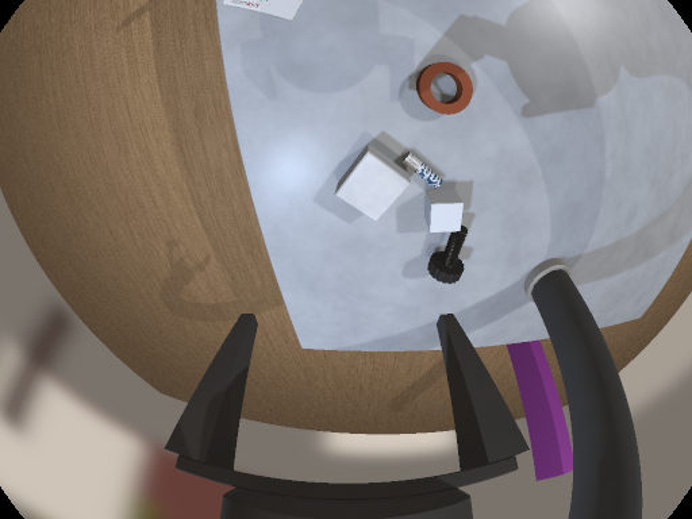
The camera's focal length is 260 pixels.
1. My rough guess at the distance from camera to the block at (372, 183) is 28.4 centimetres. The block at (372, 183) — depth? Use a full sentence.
Relative to the camera, the block at (372, 183) sits at a depth of 24.7 centimetres.
